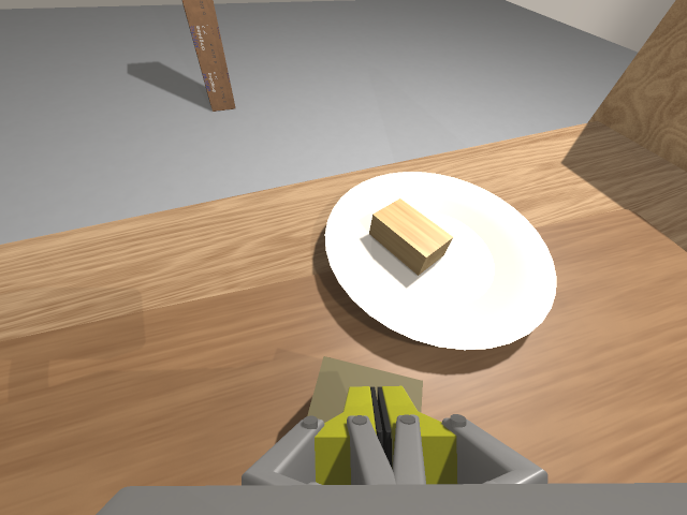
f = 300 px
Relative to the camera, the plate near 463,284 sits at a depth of 26.5 centimetres.
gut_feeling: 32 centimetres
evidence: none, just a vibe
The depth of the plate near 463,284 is 26.5 centimetres.
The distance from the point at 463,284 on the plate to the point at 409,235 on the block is 6.5 centimetres.
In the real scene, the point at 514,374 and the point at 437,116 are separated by 220.6 centimetres, point to point.
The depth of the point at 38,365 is 20.5 centimetres.
